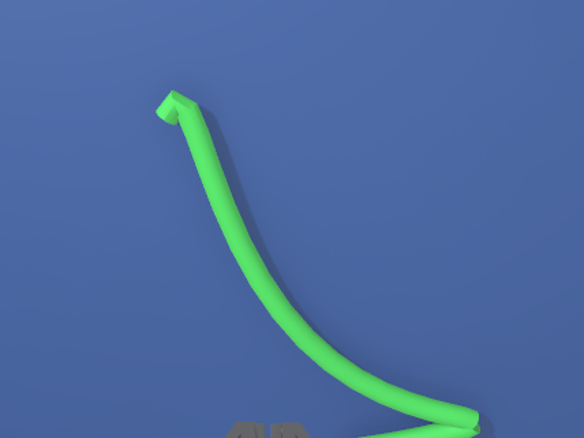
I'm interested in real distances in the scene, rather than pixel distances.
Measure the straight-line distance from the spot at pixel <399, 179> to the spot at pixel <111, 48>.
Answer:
0.082 m
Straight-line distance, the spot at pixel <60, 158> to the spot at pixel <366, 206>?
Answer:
0.085 m
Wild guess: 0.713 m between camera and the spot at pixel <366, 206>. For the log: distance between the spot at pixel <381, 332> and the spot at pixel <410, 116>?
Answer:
0.063 m
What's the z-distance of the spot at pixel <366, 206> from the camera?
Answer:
0.174 m
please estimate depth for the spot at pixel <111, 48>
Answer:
0.161 m
